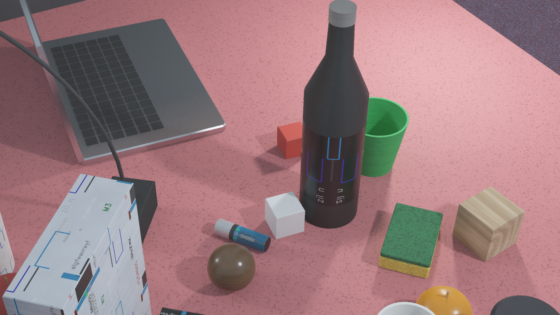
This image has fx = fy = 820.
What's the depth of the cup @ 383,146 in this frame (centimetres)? 107.4 cm
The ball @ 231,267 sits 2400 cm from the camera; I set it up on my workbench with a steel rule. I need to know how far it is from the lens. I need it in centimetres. That 2400 cm doesn't fit this picture. I'd estimate 92.9 cm.
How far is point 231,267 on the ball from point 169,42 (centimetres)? 53.5 cm
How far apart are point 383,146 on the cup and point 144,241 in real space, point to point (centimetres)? 33 cm
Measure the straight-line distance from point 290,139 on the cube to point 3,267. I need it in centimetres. 40.7 cm
